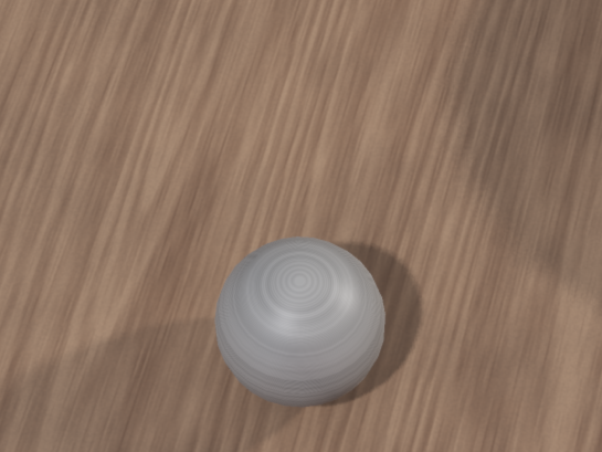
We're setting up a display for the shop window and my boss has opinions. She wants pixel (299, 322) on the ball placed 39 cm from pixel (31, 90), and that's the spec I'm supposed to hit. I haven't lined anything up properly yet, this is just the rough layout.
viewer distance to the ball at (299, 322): 52 cm
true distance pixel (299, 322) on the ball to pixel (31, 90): 12 cm
